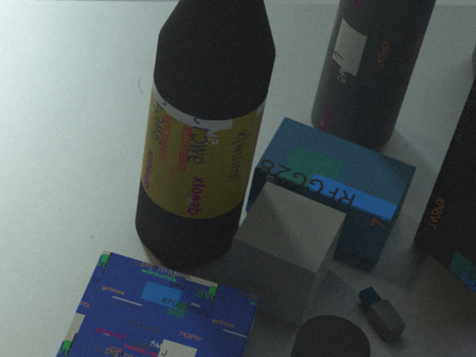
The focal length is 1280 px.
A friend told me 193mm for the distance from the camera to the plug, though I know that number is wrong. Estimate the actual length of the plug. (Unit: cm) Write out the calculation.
Distance from the camera ≈ 70.8 cm
Edge pixels: (362, 289), (398, 336)
Apparent span = √((398 - 362)² + (336 - 289)²) = 59 px
True span = distance from the camera · apparent span / focal length = 70.8 · 59 / 1280 = 3.3 cm
